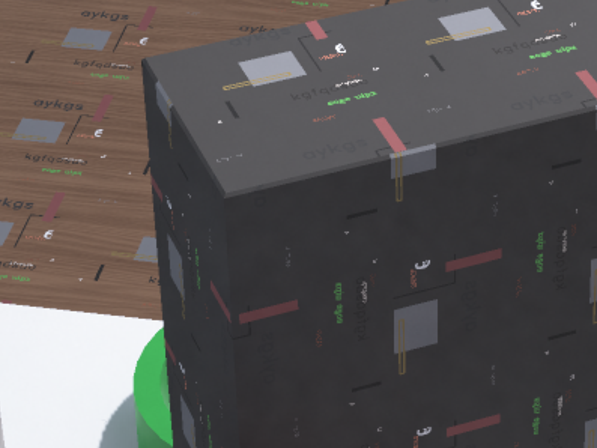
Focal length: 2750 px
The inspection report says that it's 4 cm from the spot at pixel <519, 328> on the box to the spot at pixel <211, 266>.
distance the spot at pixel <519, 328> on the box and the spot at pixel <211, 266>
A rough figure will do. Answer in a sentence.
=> I get 4 cm.
